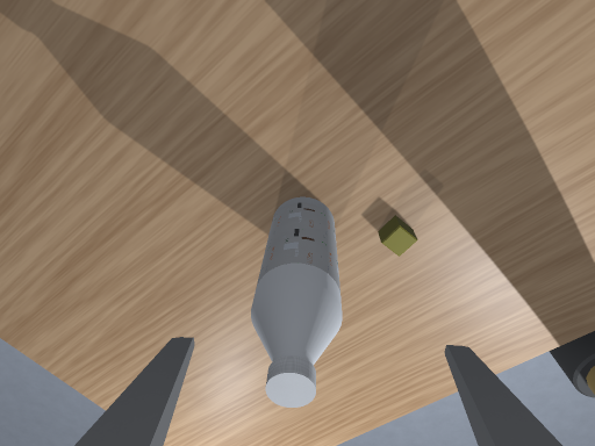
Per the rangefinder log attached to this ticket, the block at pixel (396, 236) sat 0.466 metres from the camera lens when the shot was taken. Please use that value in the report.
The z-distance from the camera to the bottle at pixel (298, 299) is 0.312 metres.
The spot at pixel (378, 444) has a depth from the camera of 2.375 metres.
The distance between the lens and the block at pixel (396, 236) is 0.466 metres.
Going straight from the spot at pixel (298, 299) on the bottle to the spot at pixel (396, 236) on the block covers 0.201 metres.
